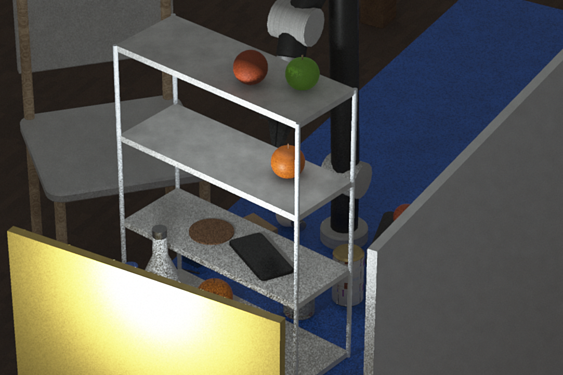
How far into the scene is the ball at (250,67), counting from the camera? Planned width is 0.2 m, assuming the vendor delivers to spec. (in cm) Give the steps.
Real size ≈ 6.6 cm
Edge pixels: (233, 67), (267, 67)
Apparent size = 267 - 233 = 34 px
Focal length ≈ 2210 px
Distance from the camera = focal length * real size / apparent size = 2210 * 6.6 / 34 = 429.0 cm
